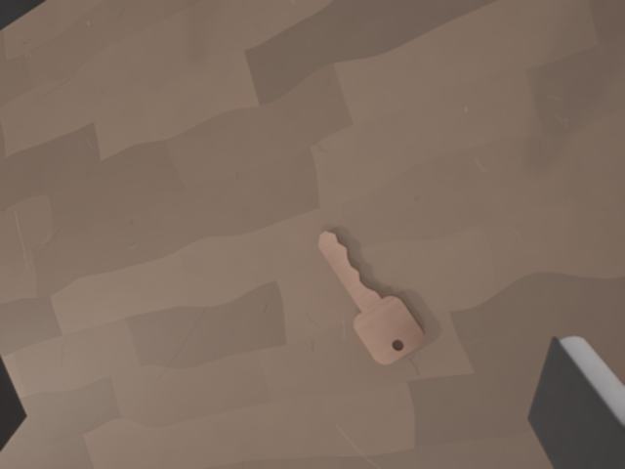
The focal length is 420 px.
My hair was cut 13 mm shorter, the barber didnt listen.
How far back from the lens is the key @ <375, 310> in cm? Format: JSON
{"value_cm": 14.8}
